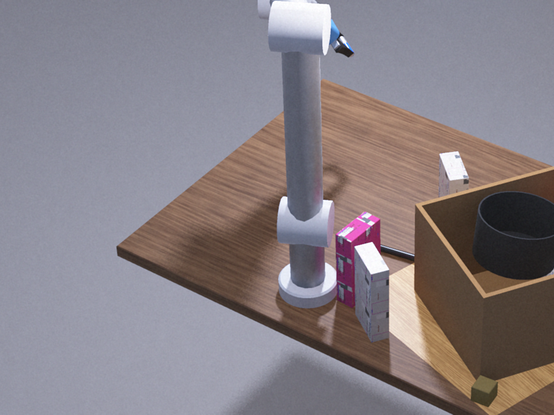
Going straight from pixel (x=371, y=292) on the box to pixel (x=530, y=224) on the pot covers 0.37 m.
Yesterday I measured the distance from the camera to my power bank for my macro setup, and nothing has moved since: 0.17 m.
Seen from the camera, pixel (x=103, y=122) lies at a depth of 5.41 m.
